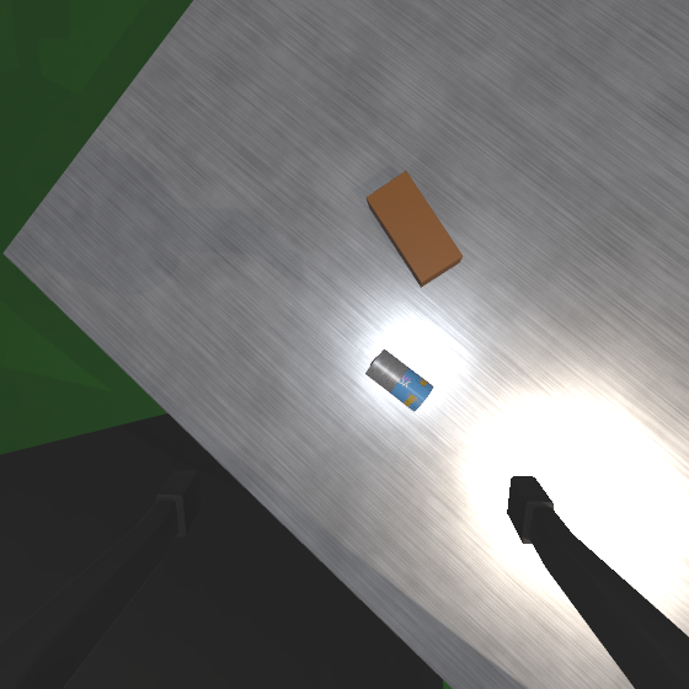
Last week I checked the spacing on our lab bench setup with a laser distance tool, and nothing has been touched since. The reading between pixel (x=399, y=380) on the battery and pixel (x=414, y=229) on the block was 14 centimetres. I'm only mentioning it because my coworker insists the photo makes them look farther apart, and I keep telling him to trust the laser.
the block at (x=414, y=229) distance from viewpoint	41 centimetres.
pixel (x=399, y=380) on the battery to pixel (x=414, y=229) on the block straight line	14 centimetres.
